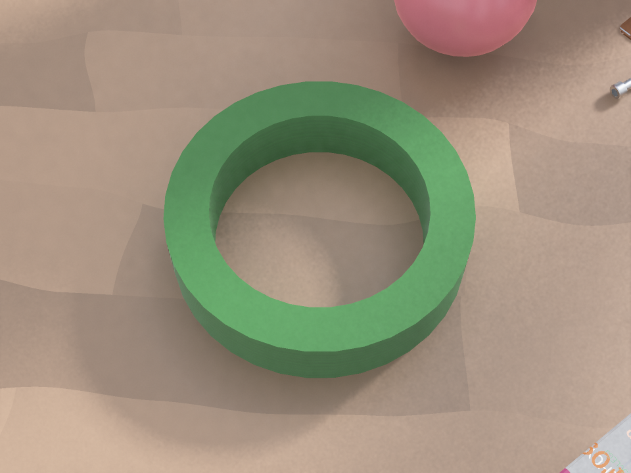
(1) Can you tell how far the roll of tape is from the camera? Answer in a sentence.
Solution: Relative to the camera, the roll of tape sits at a depth of 36.4 centimetres.
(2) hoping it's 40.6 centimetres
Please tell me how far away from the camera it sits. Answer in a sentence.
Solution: Relative to the camera, the roll of tape sits at a depth of 36.4 centimetres.
